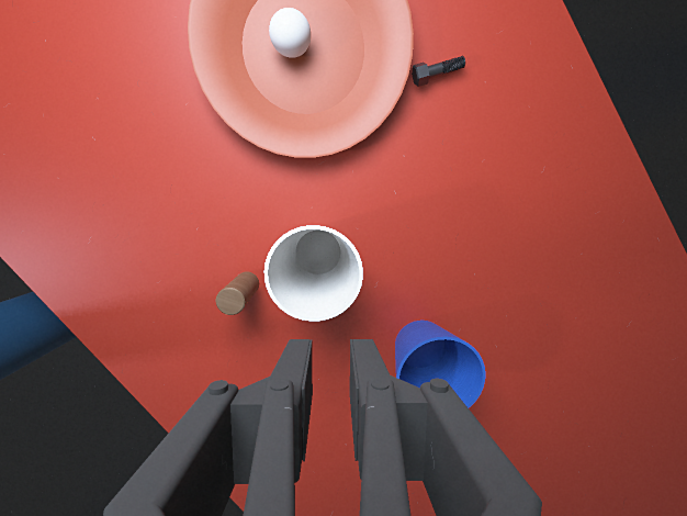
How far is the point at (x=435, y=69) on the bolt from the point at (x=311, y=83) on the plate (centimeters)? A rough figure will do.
13 cm
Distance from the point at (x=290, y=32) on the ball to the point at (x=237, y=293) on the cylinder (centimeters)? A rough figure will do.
25 cm
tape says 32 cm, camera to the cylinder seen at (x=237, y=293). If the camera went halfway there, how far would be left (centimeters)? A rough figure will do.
16 cm
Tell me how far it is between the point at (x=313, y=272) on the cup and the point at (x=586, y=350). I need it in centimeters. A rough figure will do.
36 cm
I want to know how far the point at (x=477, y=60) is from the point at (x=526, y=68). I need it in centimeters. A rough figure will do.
5 cm
